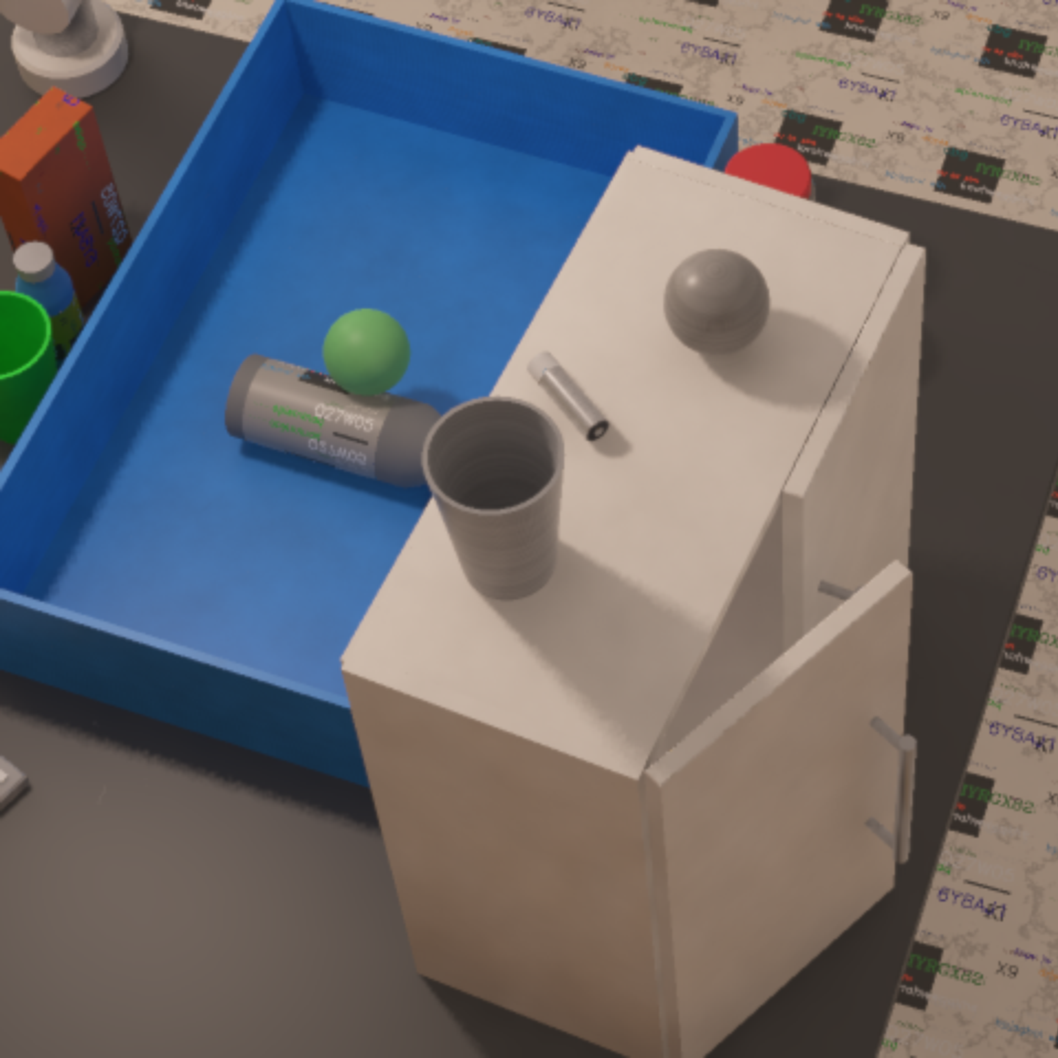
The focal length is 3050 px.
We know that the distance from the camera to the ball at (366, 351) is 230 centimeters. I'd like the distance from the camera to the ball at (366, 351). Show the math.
Distance from the camera = 230.0 cm (as stated)
No estimate is needed, so the answer is 230.0 cm.
